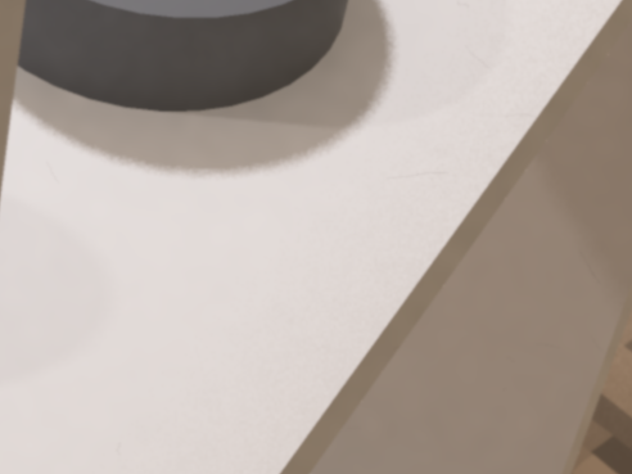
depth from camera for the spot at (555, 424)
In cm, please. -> about 68.4 cm
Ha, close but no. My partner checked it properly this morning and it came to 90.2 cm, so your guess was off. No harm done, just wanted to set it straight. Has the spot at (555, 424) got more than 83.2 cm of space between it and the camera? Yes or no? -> yes
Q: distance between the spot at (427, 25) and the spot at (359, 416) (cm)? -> about 37.9 cm
